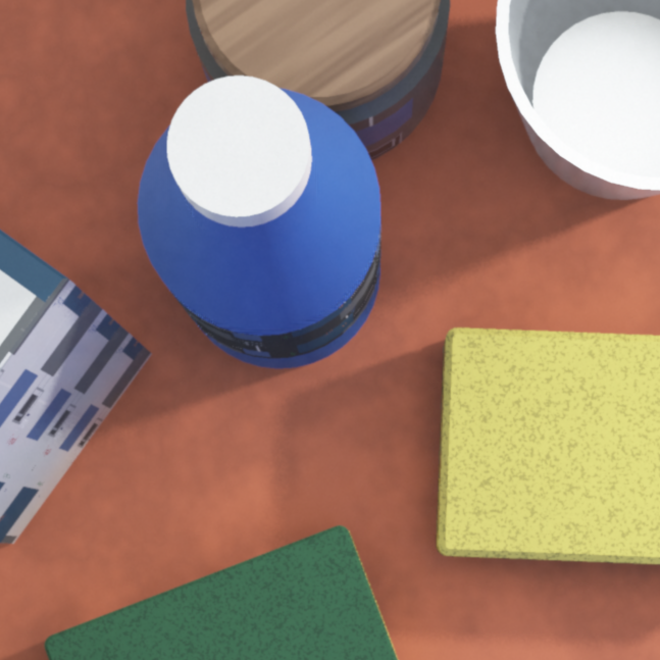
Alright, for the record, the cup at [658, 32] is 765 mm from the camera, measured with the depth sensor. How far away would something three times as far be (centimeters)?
229.5
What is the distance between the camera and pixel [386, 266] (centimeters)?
76.4
